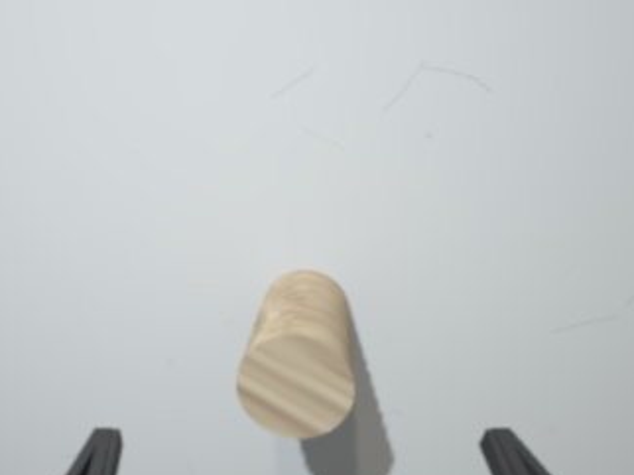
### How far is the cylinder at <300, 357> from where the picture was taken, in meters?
0.129m

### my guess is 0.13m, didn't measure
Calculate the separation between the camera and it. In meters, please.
0.129m

